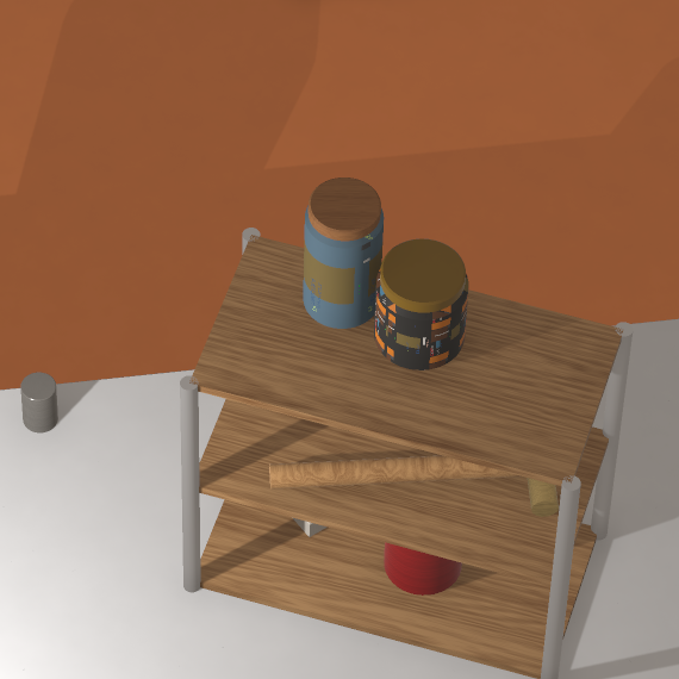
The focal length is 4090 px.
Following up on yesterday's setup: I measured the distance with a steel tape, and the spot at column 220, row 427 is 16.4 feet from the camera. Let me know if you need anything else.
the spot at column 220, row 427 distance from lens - 16.4 feet
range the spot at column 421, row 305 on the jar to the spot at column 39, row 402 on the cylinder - 2.3 feet
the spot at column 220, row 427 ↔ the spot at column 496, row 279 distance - 6.1 feet
